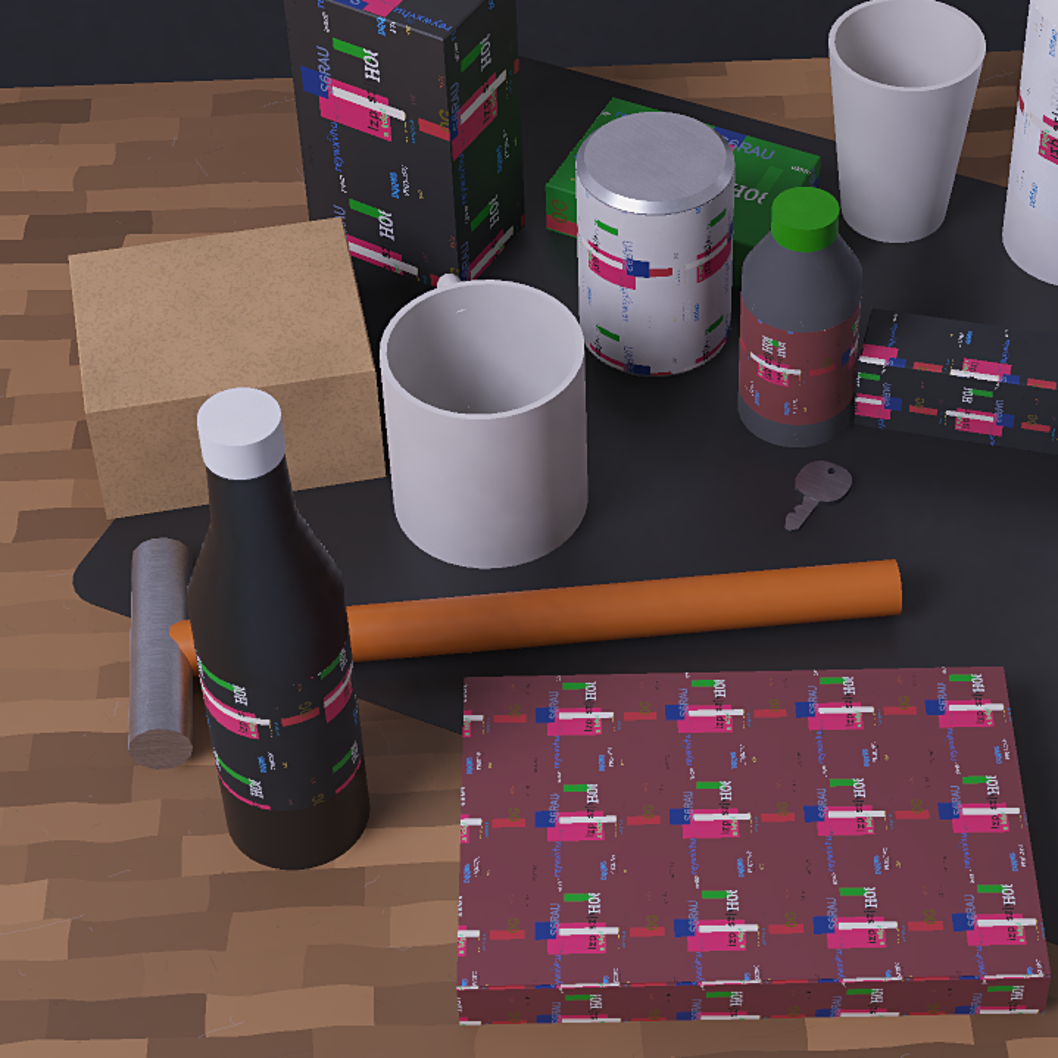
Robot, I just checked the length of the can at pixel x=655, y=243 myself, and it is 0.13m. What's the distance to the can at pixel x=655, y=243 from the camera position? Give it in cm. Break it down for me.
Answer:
Real size ≈ 13.0 cm (as stated)
Edges: (655, 112), (655, 375)
Apparent size = 375 − 112 = 263 px
Focal length ≈ 2750 px
Depth = focal length × real size / apparent size = 2750 × 13.0 / 263 = 135.9 cm
